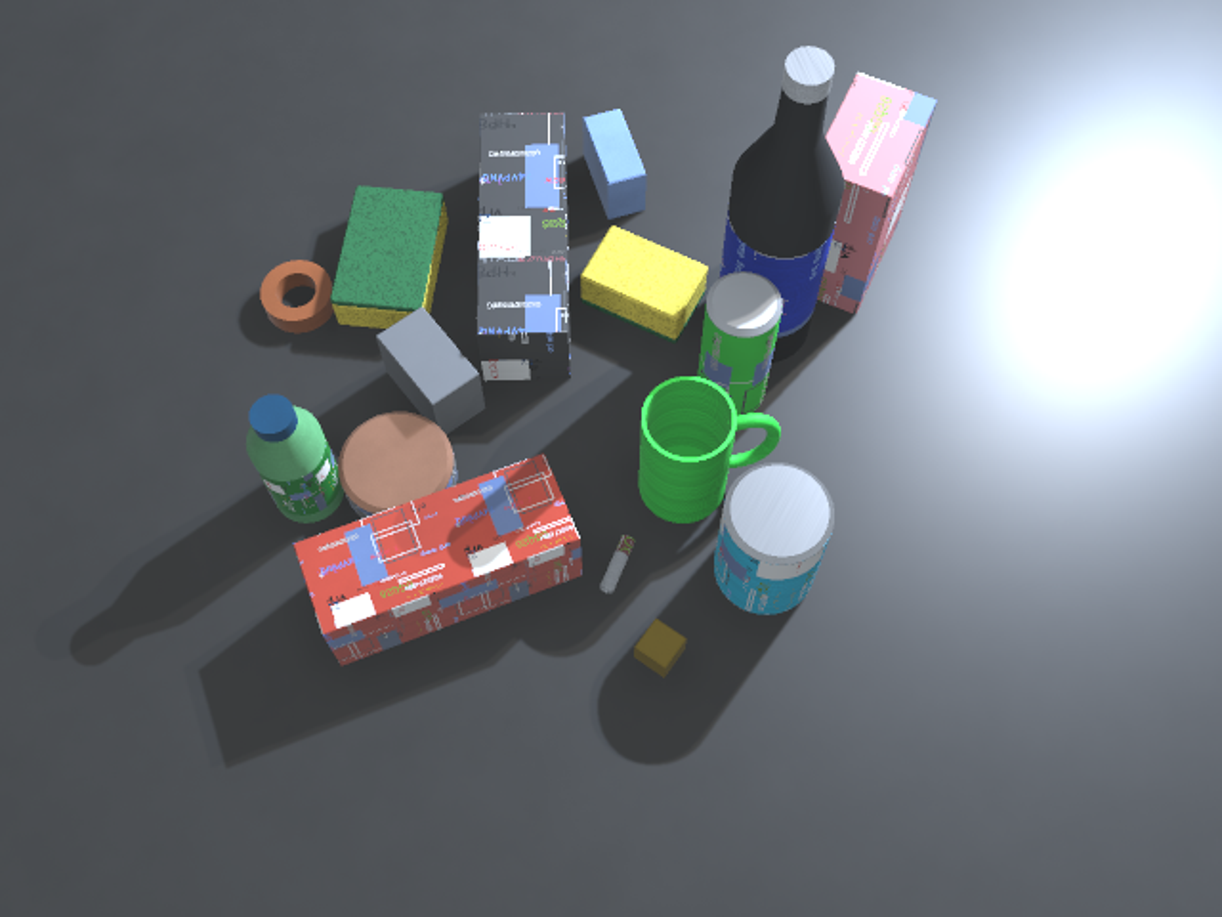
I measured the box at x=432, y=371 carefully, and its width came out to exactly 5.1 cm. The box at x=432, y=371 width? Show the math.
Actual size = 5.1 cm, as given
Answer: 5.1 cm
